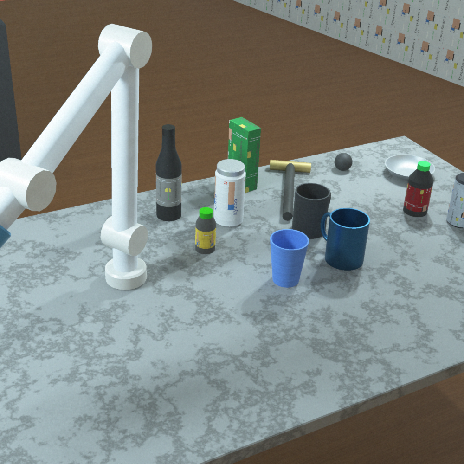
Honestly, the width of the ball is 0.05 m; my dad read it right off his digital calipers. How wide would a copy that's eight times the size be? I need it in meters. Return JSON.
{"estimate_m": 0.4}
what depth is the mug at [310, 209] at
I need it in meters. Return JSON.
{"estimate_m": 1.86}
